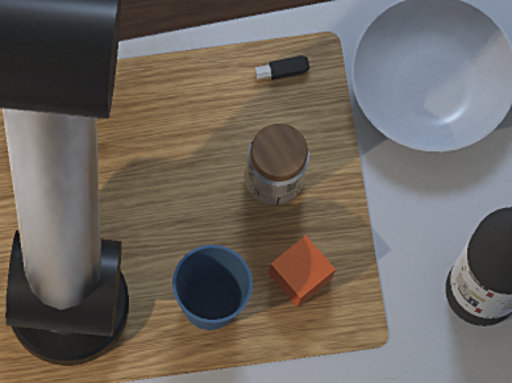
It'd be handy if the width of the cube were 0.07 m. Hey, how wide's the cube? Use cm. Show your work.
Distance ≈ 213.8 cm
Endpoints: (281, 287), (322, 254)
Span in the image = sqrt((322 - 281)^2 + (287 - 254)^2) = 53 px
Focal length ≈ 2140 px
Actual span = distance * span in the image / focal length = 213.8 * 53 / 2140 = 5.3 cm
